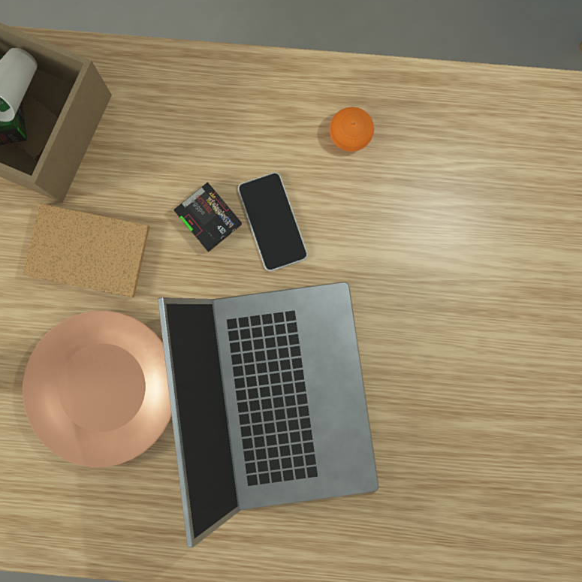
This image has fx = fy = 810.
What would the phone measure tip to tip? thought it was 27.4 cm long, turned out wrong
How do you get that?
Distance from the camera: about 133.1 cm
Edges: (257, 178), (287, 265)
Apparent size = sqrt((287 - 257)^2 + (265 - 178)^2) = 92 px
True size = distance from the camera * apparent size / focal length = 133.1 * 92 / 810 = 15.1 cm
